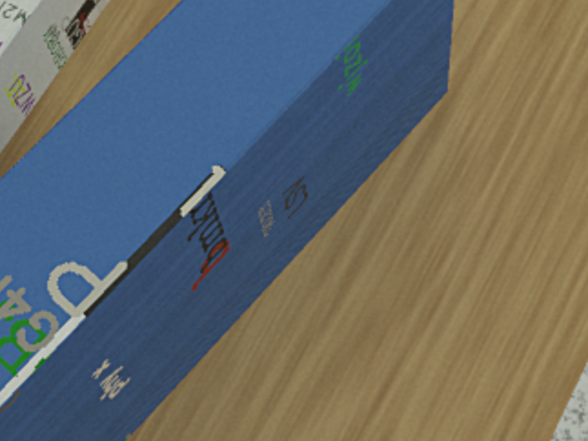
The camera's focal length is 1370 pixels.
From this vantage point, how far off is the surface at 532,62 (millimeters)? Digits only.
396
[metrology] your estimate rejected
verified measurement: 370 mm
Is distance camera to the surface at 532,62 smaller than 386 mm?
yes
